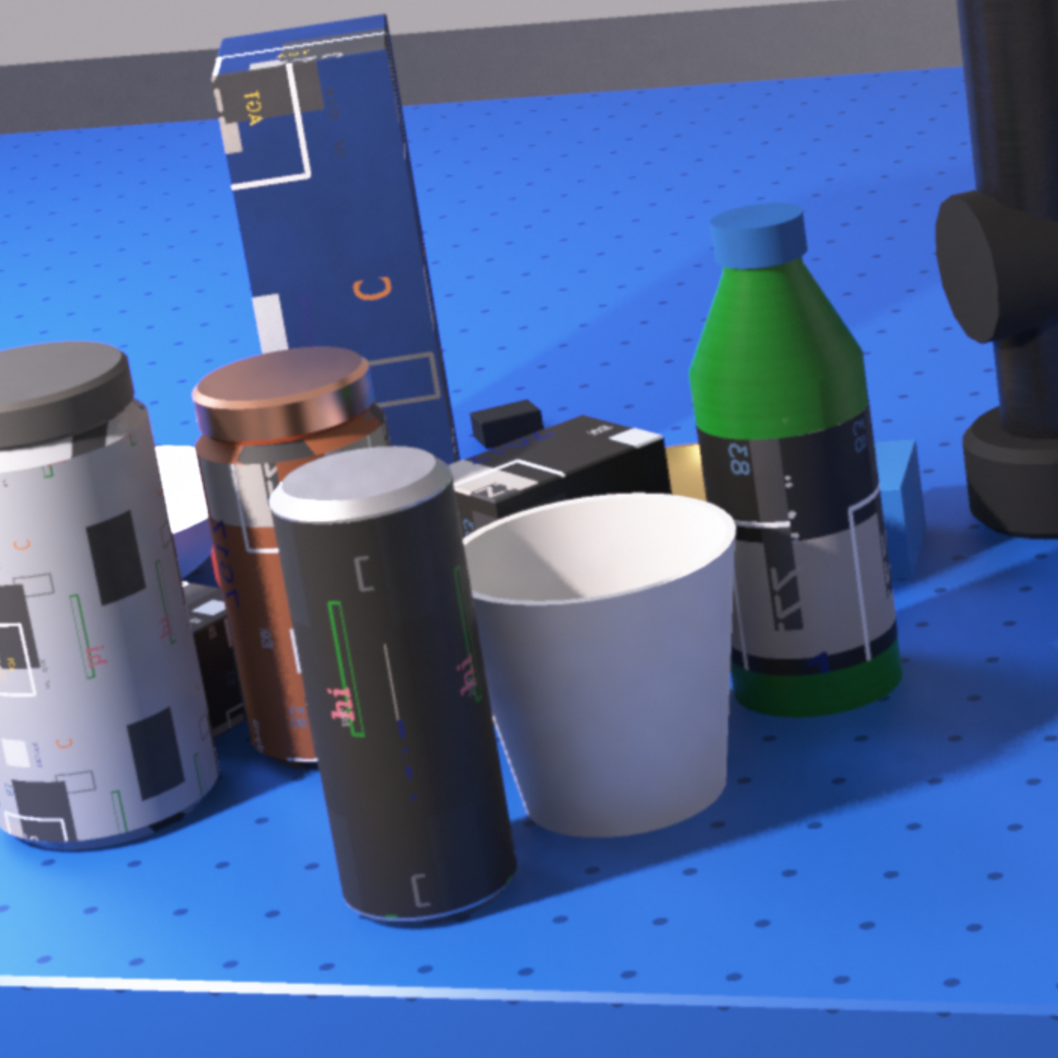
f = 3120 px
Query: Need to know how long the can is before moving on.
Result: around 5.5 in
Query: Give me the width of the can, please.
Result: That'd be about 2.1 in.
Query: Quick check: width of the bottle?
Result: Somewhere near 2.2 in.
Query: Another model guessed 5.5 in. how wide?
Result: My estimate is 2.2 in.
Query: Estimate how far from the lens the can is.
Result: Roughly 35 in.
